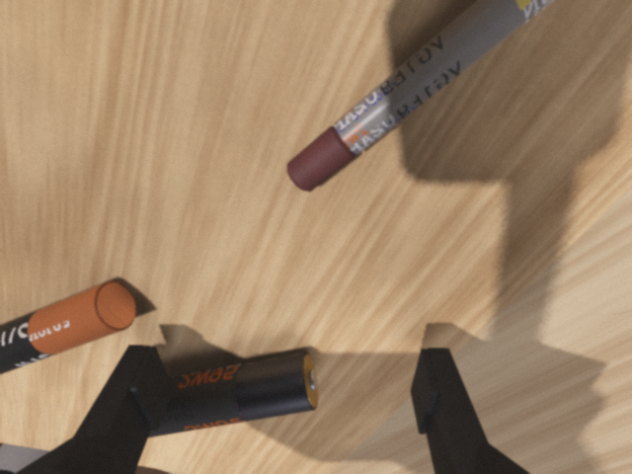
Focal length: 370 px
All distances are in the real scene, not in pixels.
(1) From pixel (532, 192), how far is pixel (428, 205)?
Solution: 2.6 cm
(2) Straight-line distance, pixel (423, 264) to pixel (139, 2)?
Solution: 8.9 cm
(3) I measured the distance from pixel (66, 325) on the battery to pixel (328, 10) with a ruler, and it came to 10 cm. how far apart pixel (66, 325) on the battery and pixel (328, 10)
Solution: 10 cm
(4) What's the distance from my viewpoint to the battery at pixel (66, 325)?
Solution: 9.9 cm
